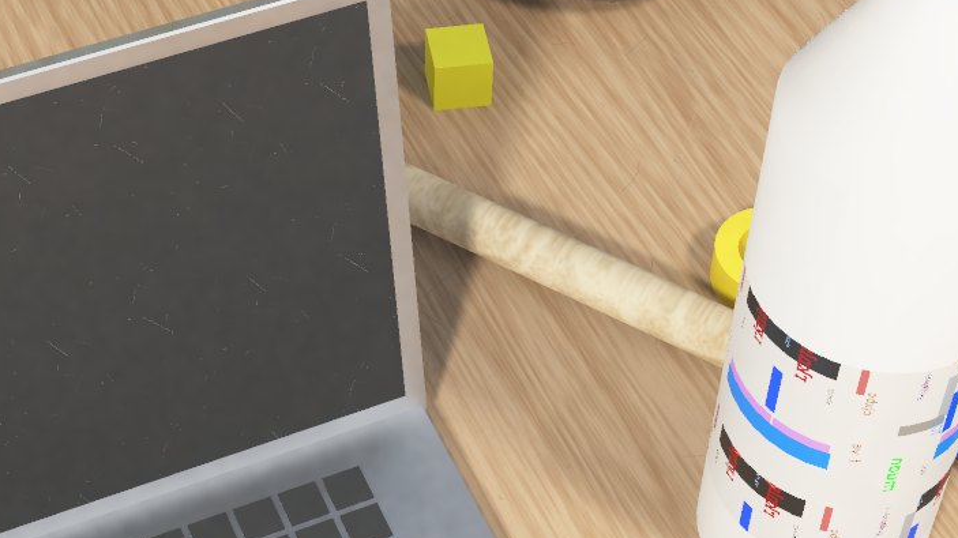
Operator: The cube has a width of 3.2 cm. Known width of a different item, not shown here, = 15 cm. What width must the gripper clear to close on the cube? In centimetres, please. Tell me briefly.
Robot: From what you told me, 3.2 cm.
